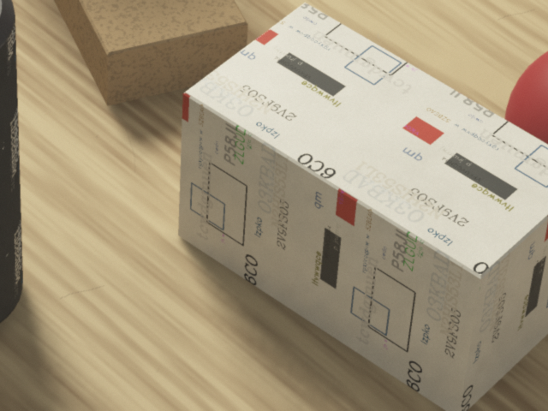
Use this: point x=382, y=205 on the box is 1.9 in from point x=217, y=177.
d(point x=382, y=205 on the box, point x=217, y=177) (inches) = 1.9
